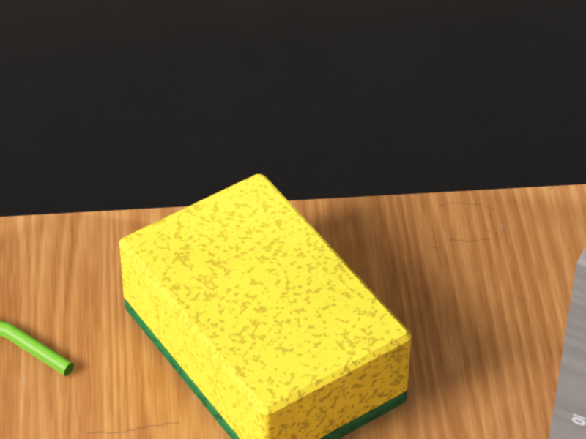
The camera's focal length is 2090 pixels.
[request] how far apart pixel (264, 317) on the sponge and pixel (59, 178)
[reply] 230 mm
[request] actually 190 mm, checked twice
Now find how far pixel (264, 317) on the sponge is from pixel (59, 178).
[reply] 190 mm
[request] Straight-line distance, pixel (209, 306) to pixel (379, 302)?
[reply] 52 mm
